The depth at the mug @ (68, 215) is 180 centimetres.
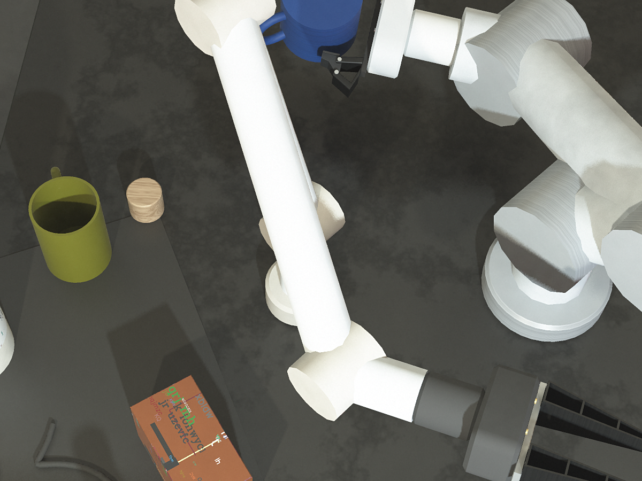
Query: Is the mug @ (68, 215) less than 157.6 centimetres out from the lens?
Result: No.
